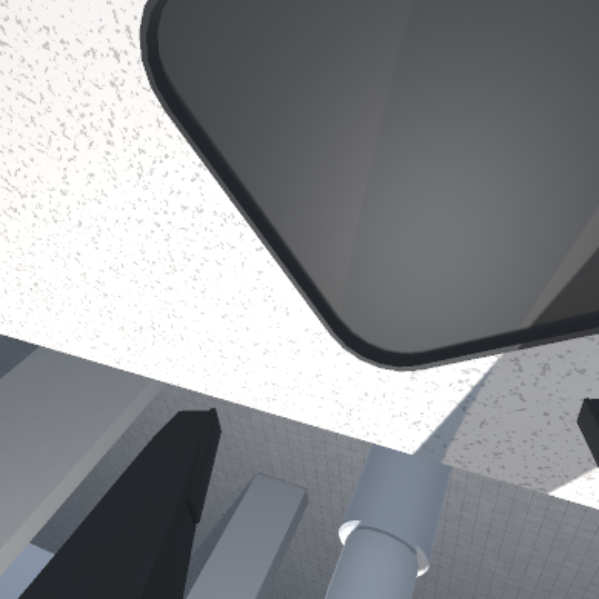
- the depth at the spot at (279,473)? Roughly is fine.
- The depth at the spot at (279,473) is 233 centimetres.
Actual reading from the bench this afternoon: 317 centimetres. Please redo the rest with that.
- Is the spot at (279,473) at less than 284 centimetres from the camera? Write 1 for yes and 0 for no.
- 0
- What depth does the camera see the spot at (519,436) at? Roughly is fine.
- Measured from the camera, the spot at (519,436) is 48 centimetres away.
